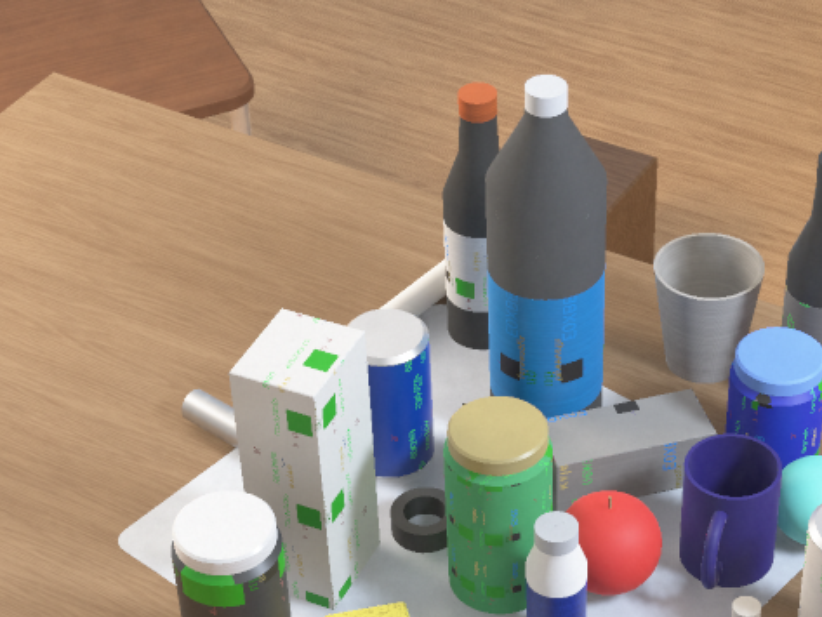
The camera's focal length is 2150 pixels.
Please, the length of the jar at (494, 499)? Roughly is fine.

~16 cm

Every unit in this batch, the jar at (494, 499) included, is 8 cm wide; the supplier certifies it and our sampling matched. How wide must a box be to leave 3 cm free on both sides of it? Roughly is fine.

14 cm

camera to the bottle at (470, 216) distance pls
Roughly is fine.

~183 cm

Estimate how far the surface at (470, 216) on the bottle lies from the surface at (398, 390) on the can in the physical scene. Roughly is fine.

~19 cm

